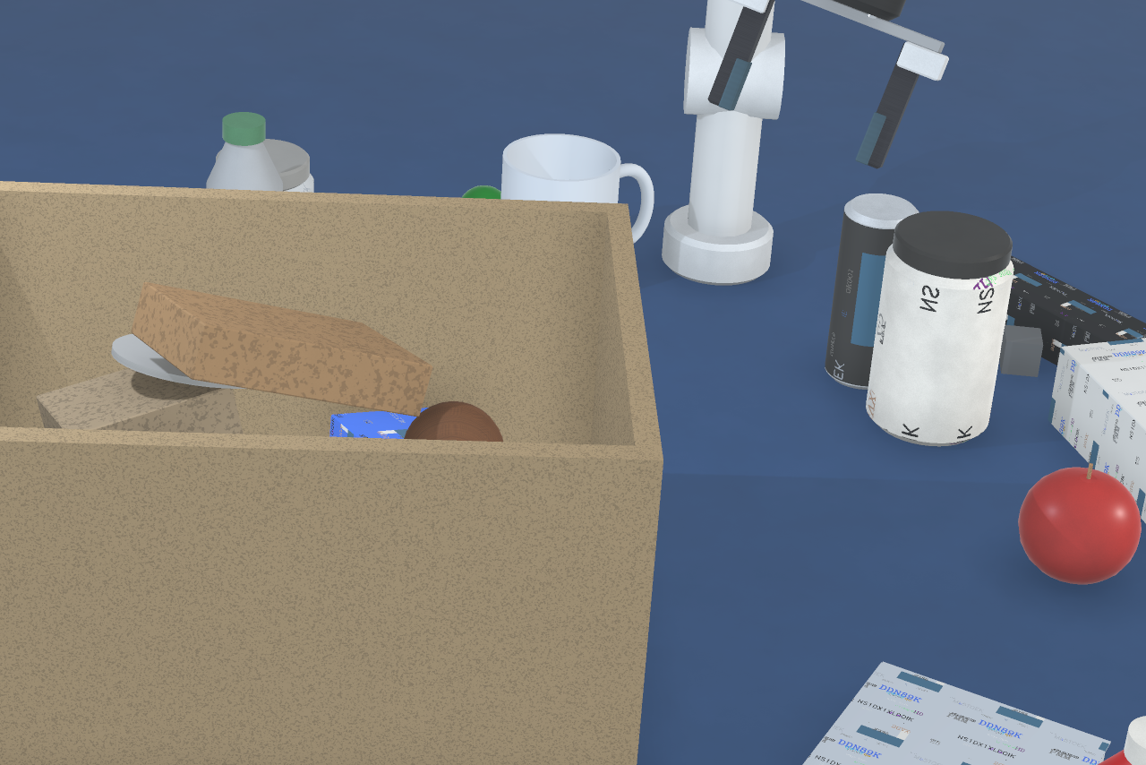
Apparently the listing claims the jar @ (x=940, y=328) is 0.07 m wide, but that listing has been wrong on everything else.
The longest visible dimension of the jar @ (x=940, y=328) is 0.16 m.
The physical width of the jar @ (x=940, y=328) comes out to 0.08 m.
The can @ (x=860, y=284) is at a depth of 1.65 m.
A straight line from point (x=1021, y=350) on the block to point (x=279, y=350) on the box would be 0.67 m long.
